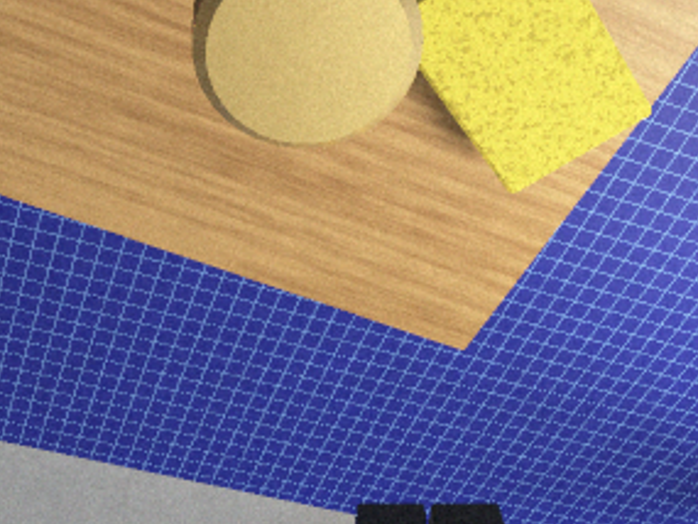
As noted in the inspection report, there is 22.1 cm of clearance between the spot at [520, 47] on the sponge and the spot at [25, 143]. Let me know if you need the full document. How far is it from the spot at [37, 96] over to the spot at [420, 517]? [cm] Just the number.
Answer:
34
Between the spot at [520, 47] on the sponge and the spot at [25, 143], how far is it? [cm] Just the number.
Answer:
22.1
